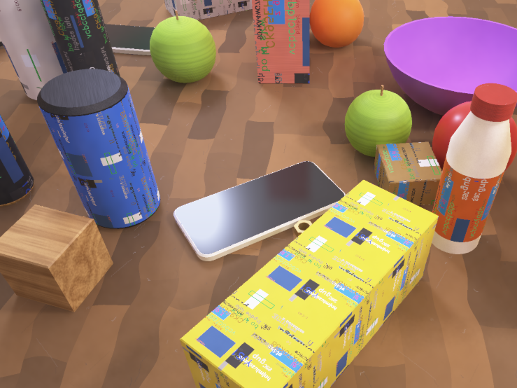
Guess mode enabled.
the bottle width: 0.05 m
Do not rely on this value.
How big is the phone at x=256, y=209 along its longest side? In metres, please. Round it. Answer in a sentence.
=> The true length of the phone at x=256, y=209, not its pixel size, is 0.15 m.
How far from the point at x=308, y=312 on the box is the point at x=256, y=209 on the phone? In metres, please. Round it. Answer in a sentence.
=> A string stretched from the point at x=256, y=209 on the phone to the point at x=308, y=312 on the box would measure 0.18 m.
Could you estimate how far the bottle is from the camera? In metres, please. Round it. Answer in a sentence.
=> The bottle sits 0.37 m from the camera.
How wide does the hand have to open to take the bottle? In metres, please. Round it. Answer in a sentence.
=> The true width of the bottle is 0.04 m.
